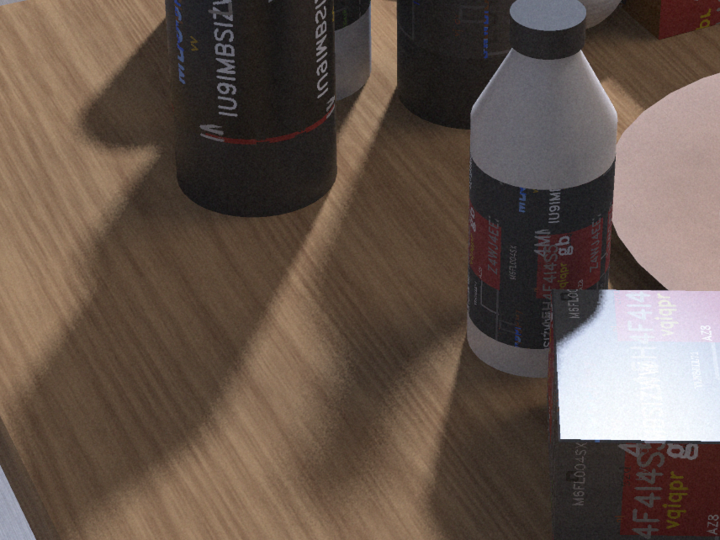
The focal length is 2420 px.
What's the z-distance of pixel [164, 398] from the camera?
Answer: ~1.007 meters
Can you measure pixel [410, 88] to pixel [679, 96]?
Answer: ~0.13 meters
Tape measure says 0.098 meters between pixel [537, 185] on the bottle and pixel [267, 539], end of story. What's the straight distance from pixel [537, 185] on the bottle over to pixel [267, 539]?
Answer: 0.098 meters
